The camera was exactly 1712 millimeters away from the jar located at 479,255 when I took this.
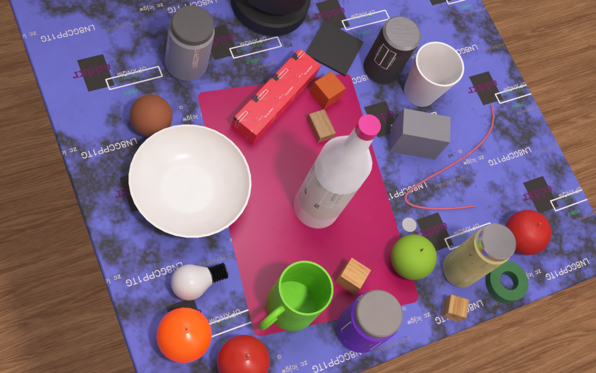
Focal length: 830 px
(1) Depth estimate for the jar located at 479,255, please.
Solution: 1712 millimeters
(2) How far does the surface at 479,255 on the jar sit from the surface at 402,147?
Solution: roughly 355 millimeters
